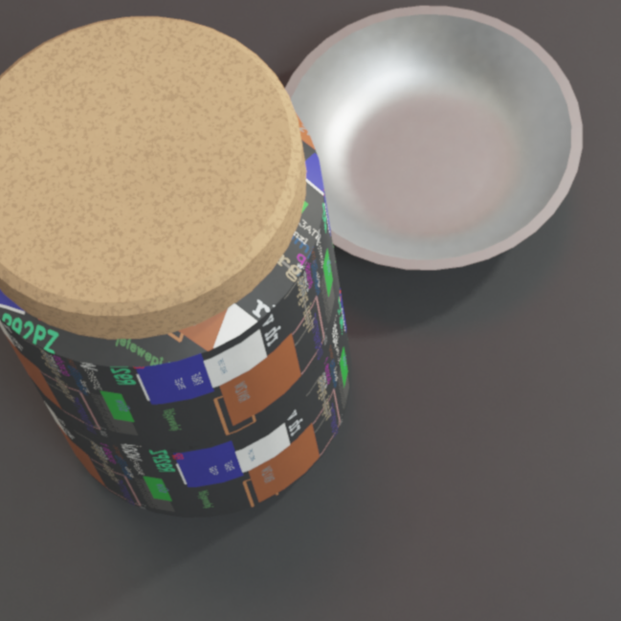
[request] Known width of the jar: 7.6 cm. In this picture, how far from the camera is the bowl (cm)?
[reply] Approximately 48.8 cm.
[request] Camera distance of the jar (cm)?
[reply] Approximately 33.7 cm.
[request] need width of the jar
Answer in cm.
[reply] 7.6 cm.
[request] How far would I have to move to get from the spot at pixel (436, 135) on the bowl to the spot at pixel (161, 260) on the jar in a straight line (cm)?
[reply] Approximately 16.5 cm.
